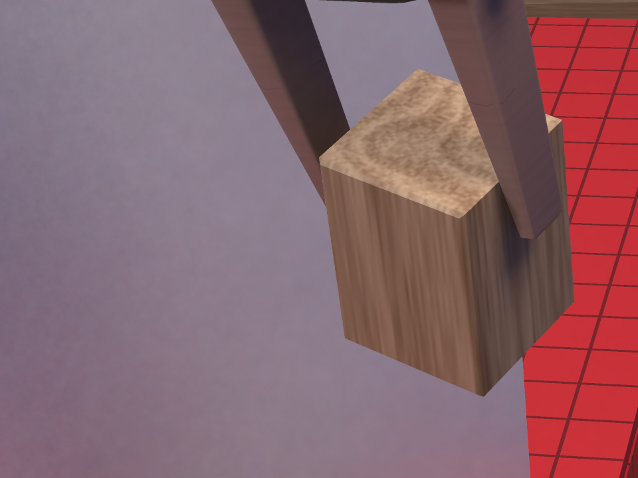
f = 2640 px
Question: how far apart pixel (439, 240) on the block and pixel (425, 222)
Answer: roughly 6 mm

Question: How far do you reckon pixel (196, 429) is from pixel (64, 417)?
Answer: roughly 47 mm

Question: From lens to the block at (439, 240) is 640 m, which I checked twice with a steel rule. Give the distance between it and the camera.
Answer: I think there's been a mix-up: it looks like 637 mm, not 640 m.

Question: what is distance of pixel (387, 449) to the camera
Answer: roughly 890 mm

